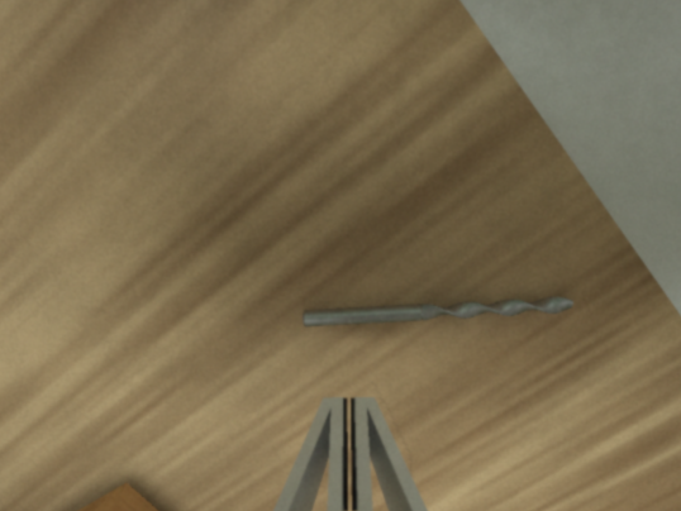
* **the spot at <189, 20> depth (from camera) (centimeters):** 10
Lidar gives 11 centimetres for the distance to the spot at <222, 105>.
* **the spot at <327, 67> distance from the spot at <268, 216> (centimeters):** 3
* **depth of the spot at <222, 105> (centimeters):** 11
